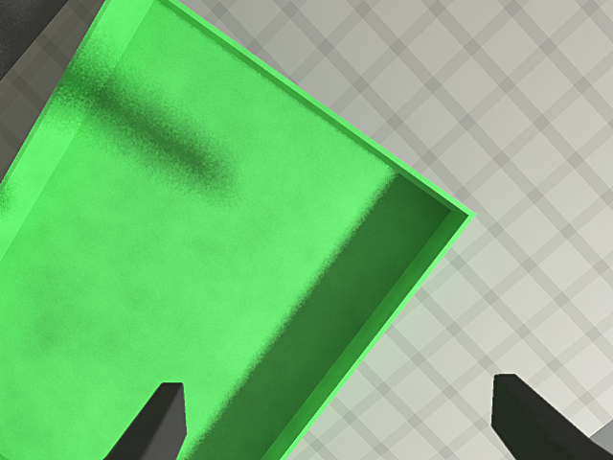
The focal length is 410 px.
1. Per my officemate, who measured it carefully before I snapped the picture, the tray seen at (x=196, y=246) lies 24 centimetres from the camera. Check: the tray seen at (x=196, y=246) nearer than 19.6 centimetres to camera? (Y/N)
N.
